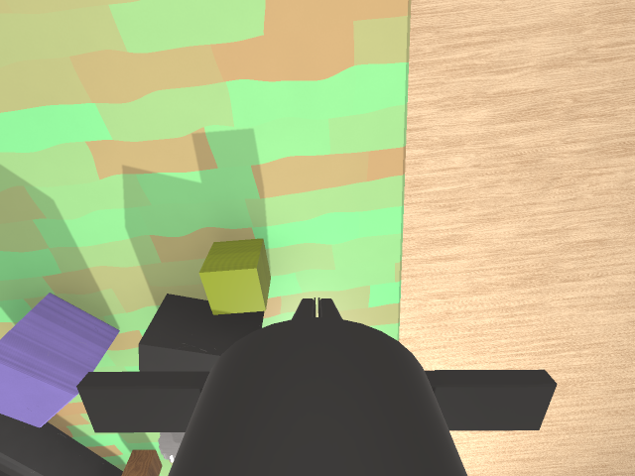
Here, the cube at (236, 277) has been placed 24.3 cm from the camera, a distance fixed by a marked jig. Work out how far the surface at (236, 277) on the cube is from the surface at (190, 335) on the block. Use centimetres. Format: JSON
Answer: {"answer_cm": 7.8}
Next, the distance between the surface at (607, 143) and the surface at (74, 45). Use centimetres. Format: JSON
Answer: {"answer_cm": 191.2}
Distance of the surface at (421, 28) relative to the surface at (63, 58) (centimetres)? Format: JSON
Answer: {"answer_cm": 128.8}
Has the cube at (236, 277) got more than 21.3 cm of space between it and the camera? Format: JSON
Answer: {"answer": true}
